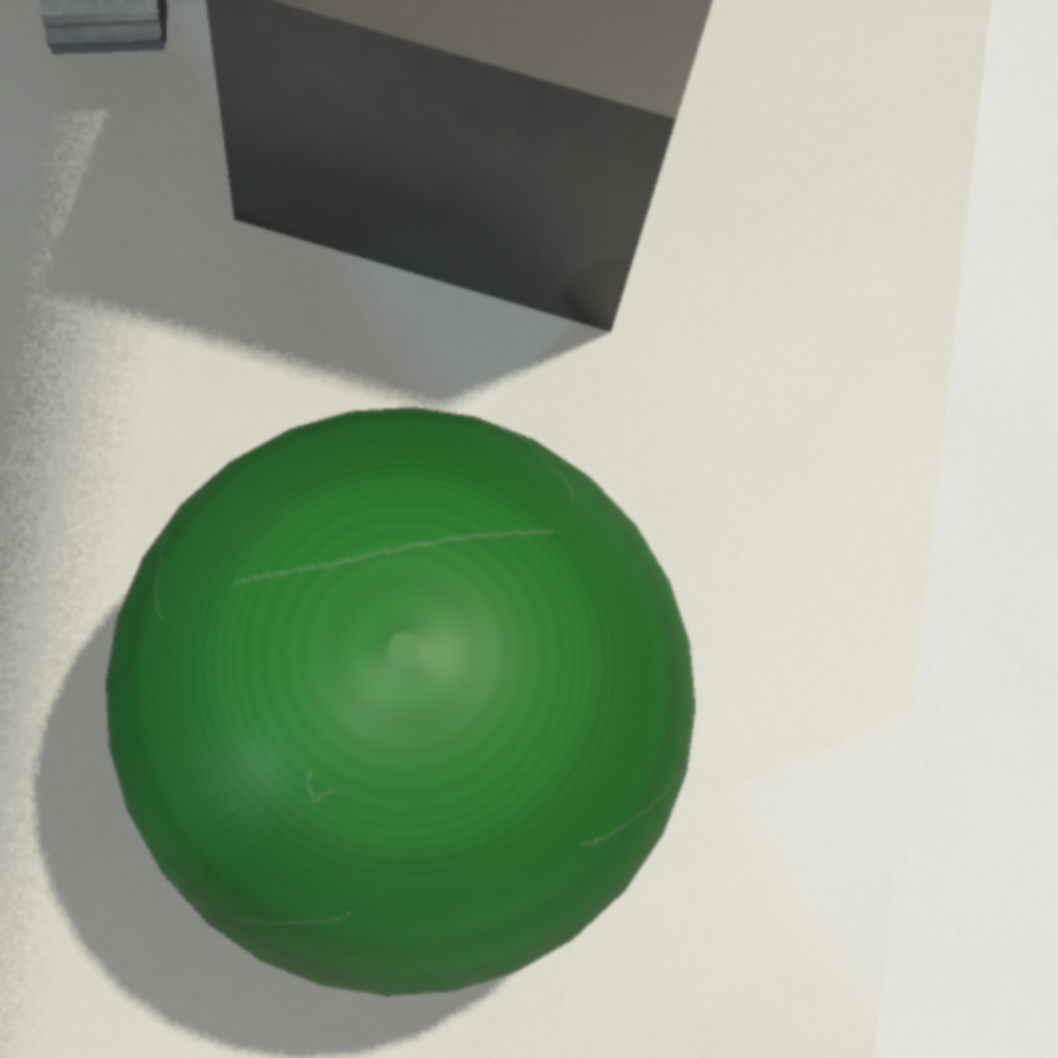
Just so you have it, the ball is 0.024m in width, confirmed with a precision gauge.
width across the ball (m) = 0.024
